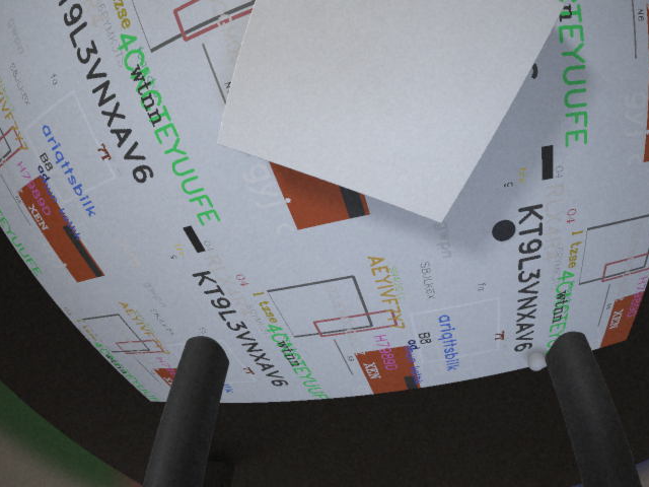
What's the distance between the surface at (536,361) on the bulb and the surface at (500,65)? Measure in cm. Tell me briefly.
Close to 41.3 centimeters.
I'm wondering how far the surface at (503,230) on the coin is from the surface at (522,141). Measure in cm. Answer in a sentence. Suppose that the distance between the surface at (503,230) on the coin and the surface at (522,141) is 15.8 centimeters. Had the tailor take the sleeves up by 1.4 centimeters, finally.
No need to estimate: it's 15.8 centimeters.
